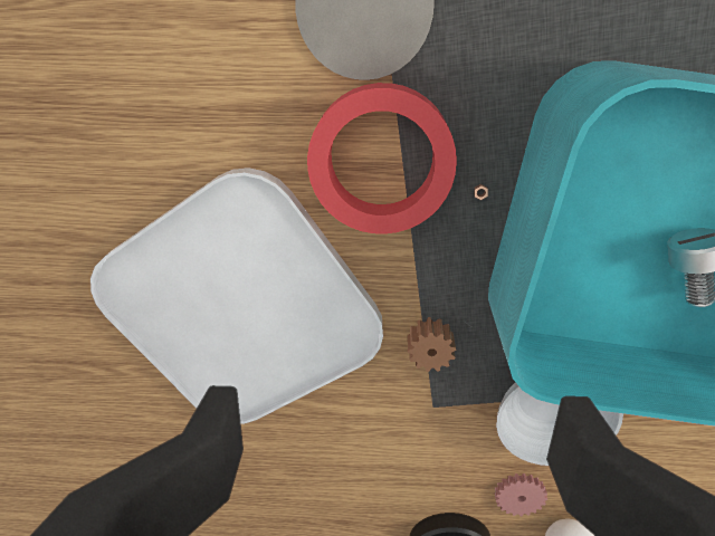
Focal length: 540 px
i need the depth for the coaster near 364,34 364mm
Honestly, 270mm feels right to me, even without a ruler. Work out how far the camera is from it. 364mm
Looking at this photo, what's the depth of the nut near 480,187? 406mm
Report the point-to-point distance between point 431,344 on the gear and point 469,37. 236mm
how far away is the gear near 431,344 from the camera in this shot 450mm
